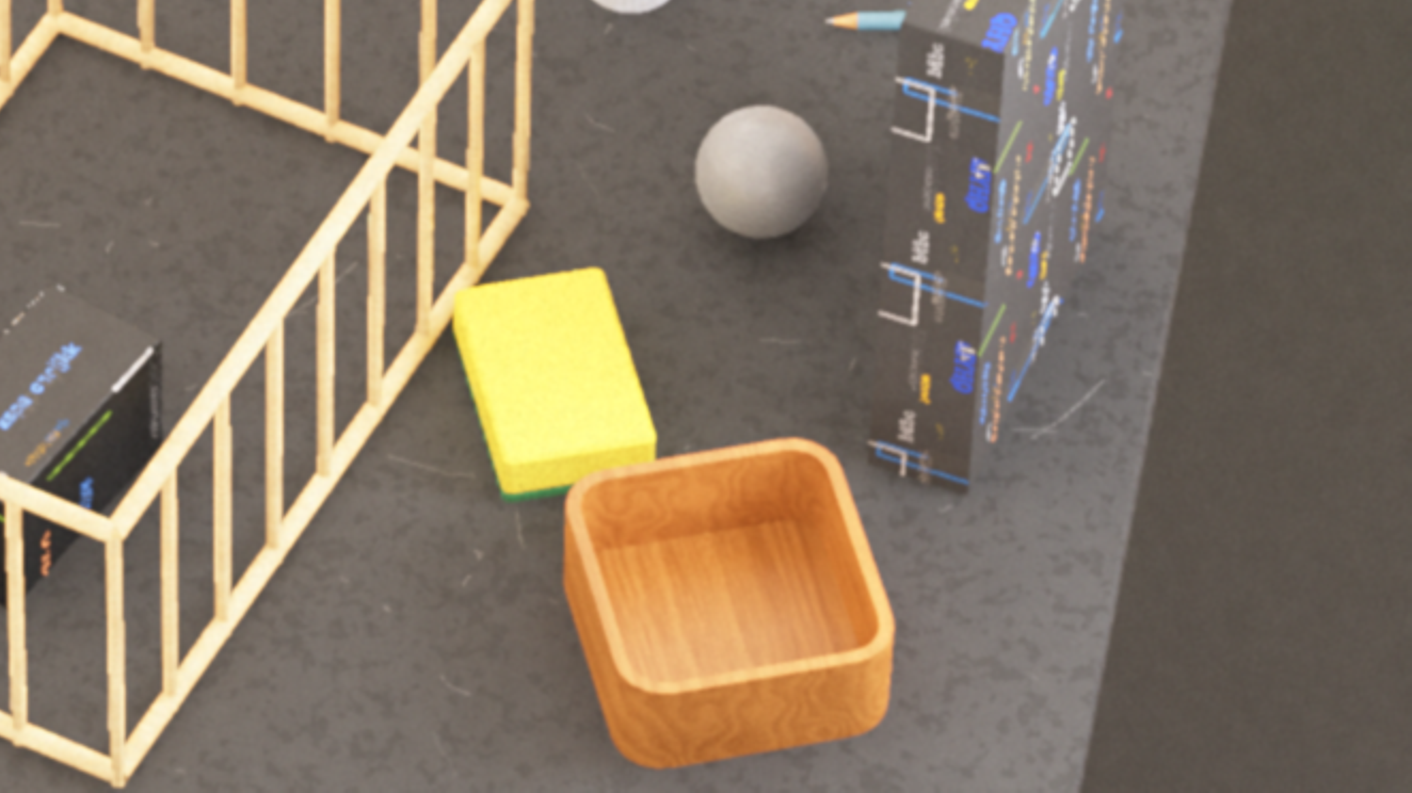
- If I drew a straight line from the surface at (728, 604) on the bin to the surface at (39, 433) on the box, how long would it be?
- 0.33 m
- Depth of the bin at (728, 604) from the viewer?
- 4.26 m
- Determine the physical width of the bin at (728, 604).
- 0.14 m
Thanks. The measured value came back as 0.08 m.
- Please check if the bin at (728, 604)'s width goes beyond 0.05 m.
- yep
